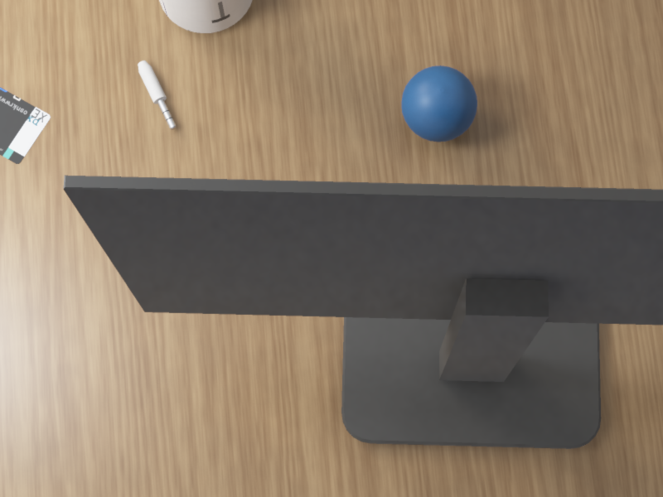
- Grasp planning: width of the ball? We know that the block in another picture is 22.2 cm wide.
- 6.5 cm
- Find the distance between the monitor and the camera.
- 93.6 cm
